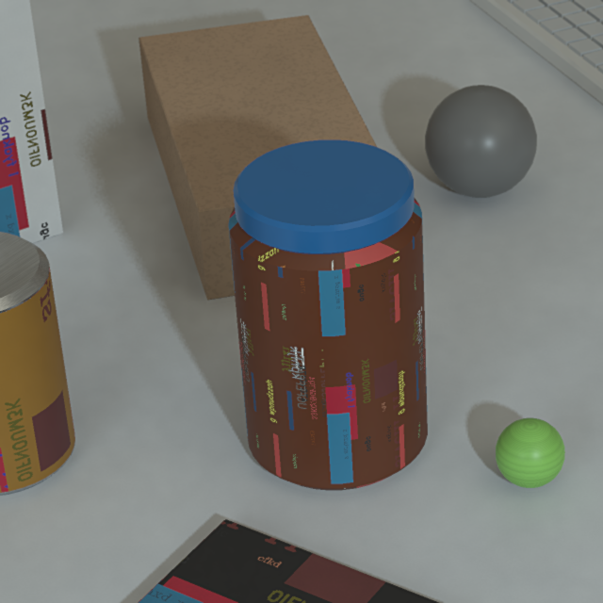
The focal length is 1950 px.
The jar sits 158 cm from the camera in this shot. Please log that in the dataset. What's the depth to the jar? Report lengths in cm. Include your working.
Depth = 158.0 cm (your figure)
No estimate is needed, so the answer is 158.0 cm.
